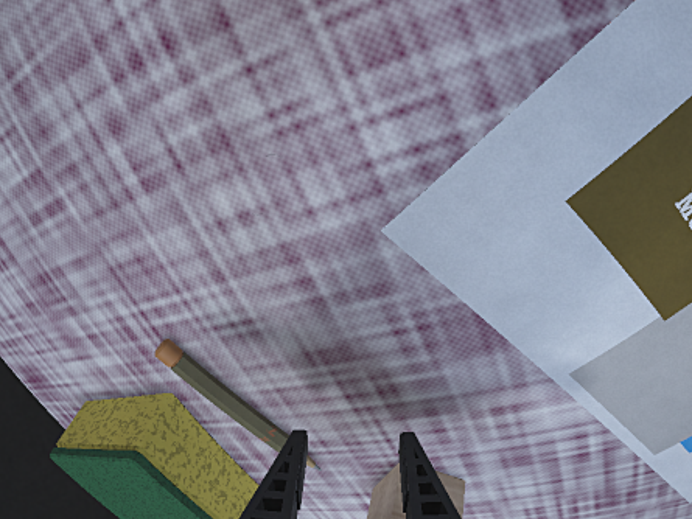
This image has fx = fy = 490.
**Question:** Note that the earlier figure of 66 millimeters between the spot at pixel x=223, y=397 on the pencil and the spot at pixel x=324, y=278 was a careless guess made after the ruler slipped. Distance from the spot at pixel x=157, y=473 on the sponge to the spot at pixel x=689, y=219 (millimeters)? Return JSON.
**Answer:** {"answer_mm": 205}

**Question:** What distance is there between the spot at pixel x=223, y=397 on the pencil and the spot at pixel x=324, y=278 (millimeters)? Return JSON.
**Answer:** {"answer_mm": 72}

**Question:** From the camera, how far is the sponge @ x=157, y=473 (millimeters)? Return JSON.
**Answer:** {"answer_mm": 175}

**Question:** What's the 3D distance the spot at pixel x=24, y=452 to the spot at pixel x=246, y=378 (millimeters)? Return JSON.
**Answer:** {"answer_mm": 549}

